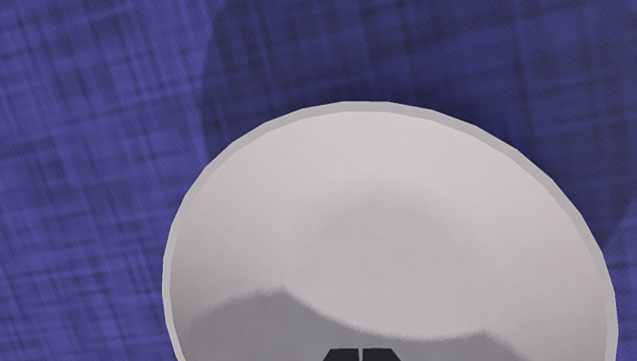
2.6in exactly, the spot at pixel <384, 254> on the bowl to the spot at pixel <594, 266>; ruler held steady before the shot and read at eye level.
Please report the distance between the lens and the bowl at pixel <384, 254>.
7.8in
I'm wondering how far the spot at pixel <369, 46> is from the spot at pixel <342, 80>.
0.5in
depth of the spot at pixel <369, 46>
7.2in
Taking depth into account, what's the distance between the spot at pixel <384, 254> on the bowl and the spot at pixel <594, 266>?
2.6in
